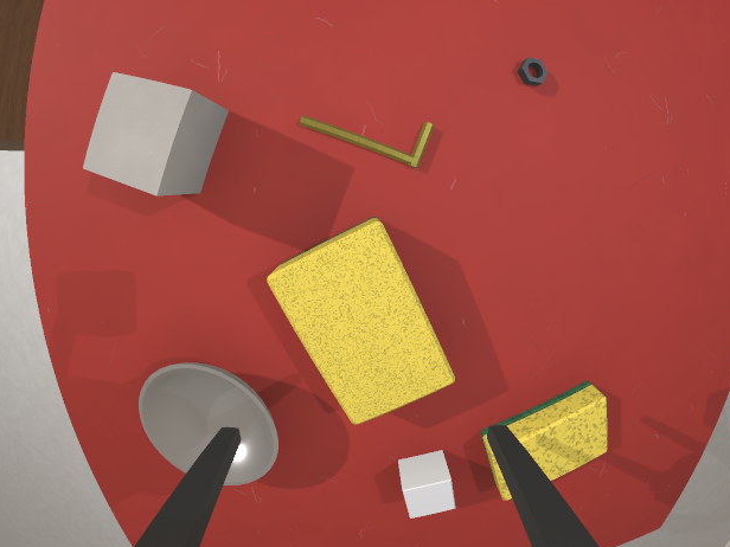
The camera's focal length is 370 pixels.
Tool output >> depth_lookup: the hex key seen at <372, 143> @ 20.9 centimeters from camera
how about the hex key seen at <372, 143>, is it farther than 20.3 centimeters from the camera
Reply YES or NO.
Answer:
YES
